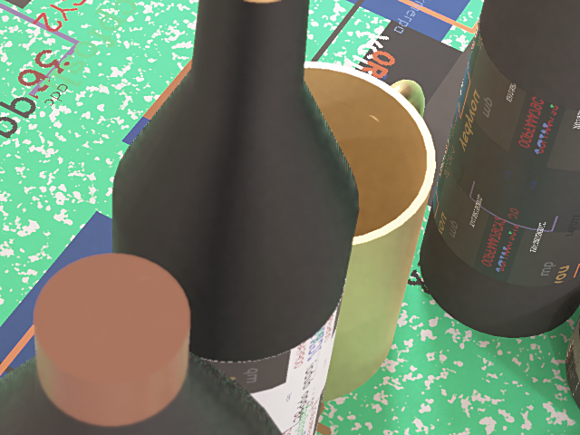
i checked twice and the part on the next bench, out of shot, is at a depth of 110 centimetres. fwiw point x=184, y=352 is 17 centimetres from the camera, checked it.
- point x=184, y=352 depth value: 17 centimetres
